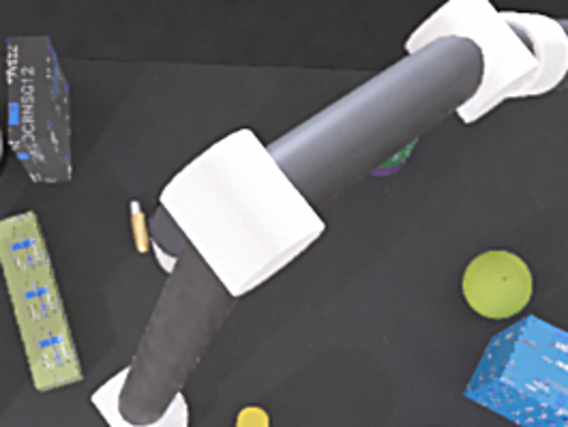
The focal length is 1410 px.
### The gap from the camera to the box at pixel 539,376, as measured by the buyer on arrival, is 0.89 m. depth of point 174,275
0.59 m.

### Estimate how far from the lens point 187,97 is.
1.06 m.

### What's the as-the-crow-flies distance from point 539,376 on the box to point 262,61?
0.78 m.

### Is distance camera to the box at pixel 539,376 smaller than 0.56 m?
No.

